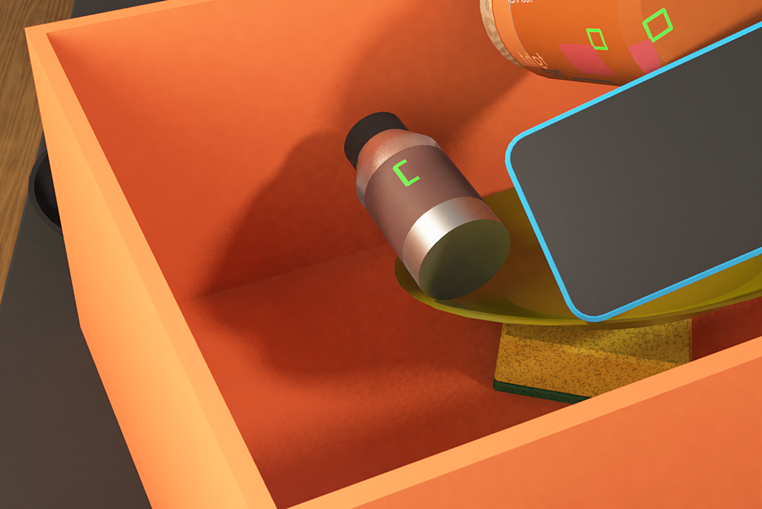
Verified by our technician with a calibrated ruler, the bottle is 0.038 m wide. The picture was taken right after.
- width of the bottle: 0.038 m
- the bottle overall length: 0.086 m
